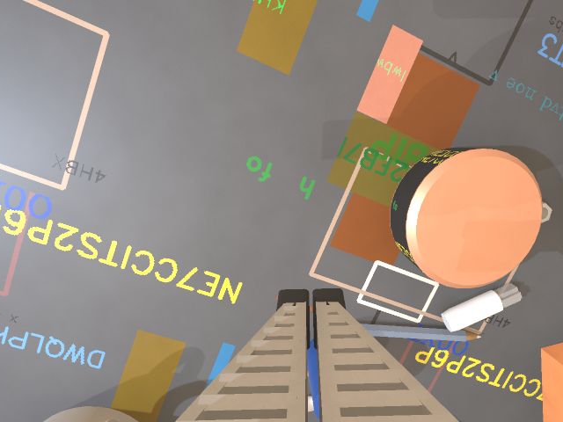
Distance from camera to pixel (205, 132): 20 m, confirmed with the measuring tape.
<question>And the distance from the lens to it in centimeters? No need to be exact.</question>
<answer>20 m can't be right. It looks like about 20 cm.</answer>
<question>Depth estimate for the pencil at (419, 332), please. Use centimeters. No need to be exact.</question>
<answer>22 cm</answer>
